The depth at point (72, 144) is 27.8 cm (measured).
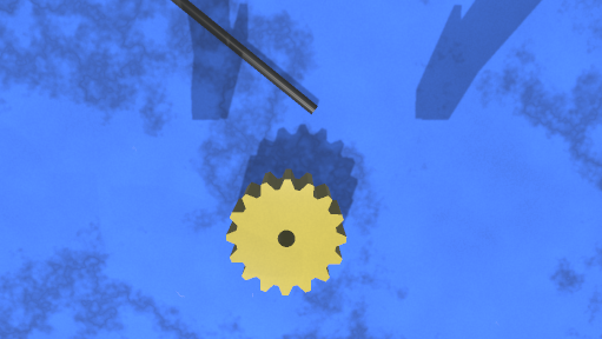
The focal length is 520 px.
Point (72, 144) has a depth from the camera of 27.8 cm.
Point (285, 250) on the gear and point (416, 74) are 11.4 cm apart.
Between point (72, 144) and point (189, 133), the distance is 6.2 cm.
